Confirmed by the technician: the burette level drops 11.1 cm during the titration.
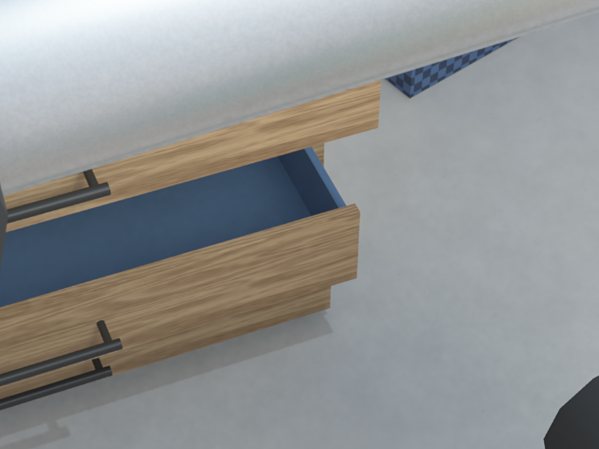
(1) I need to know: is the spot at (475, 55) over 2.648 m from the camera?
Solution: no
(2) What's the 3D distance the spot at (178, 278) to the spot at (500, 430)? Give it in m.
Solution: 0.379
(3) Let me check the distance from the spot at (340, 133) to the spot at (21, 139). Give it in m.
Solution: 0.976
